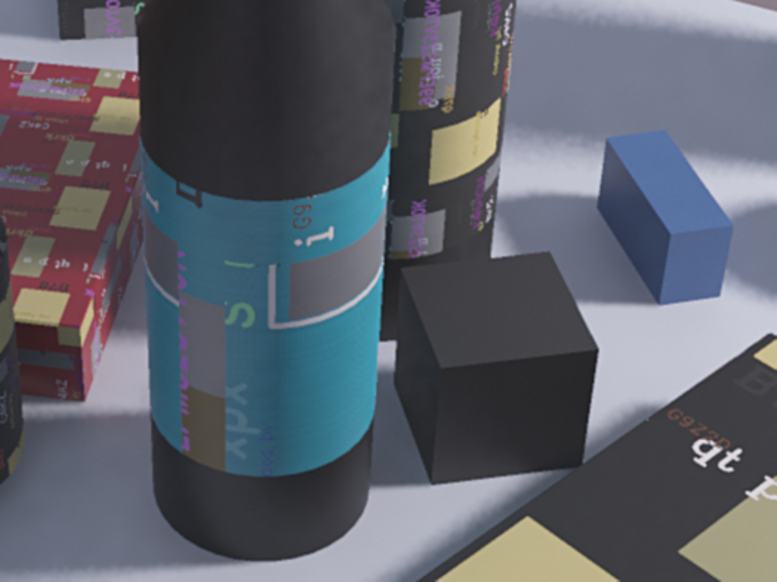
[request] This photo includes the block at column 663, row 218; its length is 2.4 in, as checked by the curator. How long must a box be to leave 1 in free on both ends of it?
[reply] 4.4 in.
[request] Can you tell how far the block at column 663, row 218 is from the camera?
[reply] About 23.5 in.
